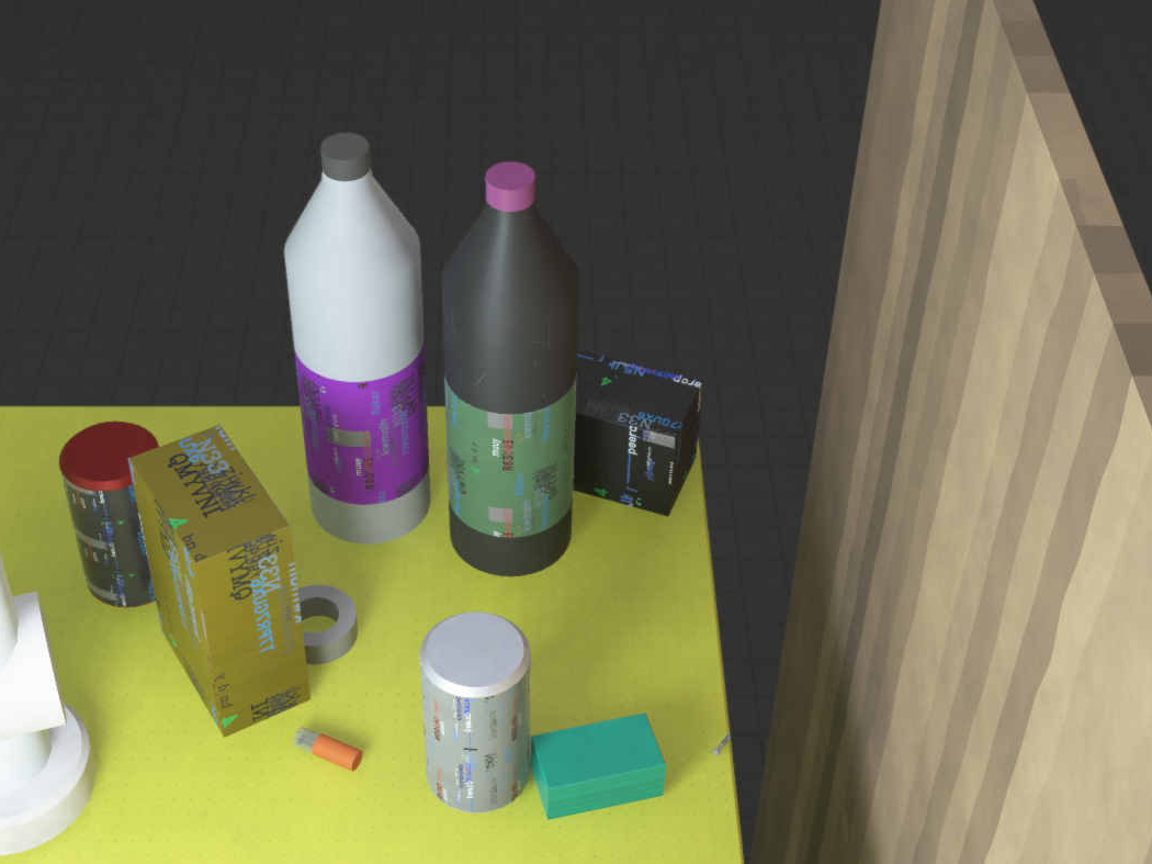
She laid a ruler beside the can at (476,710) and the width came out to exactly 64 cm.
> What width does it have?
Roughly 64 mm. The 64 cm figure must have the wrong number or unit.
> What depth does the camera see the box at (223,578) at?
around 1112 mm
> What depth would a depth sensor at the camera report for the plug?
around 1183 mm
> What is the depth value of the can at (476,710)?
around 1087 mm
